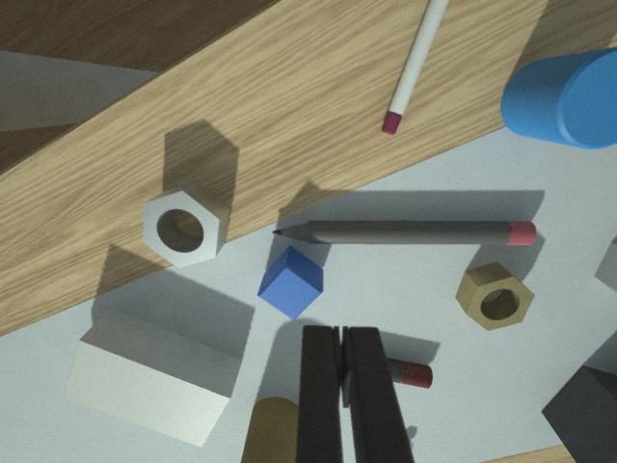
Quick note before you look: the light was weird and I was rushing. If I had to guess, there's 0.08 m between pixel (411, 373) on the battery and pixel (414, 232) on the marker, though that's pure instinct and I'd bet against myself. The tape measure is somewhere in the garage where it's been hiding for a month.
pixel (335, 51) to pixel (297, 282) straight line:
0.11 m.
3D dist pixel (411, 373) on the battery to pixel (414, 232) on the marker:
0.1 m.
